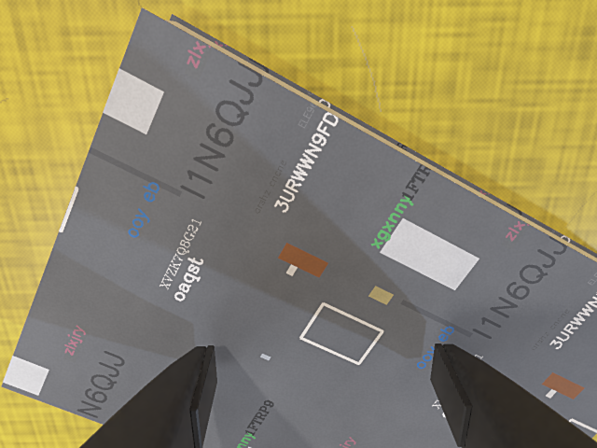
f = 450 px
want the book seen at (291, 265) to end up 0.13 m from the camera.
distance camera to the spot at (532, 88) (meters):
0.16
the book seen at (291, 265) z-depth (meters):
0.15
